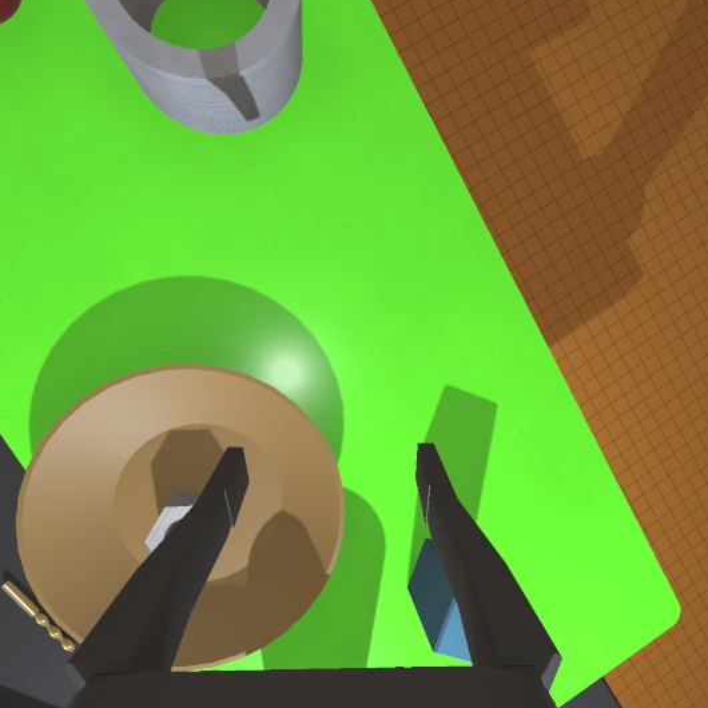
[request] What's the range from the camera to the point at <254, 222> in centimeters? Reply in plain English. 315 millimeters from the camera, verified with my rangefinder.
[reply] The camera sees the point at <254, 222> at a depth of 31.5 centimeters.
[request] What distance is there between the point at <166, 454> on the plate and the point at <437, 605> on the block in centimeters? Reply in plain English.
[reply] The Euclidean distance from the point at <166, 454> on the plate to the point at <437, 605> on the block measures 25.2 centimeters.
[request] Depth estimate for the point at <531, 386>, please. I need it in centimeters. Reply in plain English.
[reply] Relative to the camera, the point at <531, 386> sits at a depth of 35.2 centimeters.
